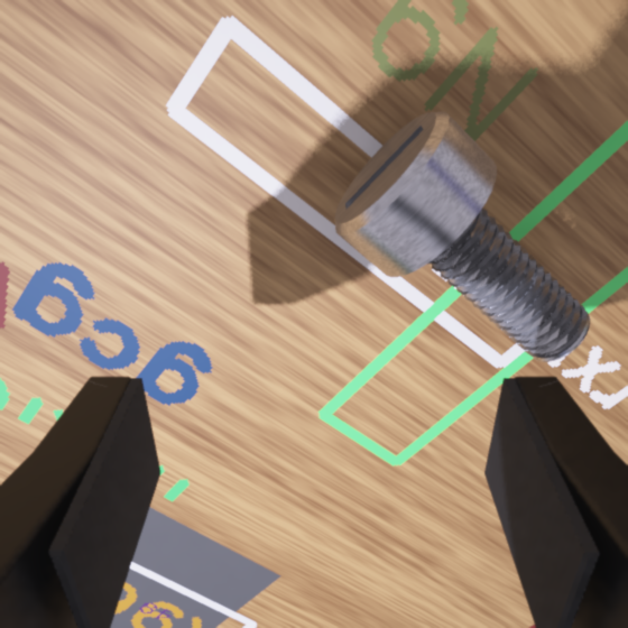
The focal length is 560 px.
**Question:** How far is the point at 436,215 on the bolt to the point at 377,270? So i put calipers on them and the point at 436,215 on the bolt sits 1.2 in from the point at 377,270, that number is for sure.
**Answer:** 1.2 in

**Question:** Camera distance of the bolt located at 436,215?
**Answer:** 2.9 in

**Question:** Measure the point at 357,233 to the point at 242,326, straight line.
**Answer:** 1.6 in

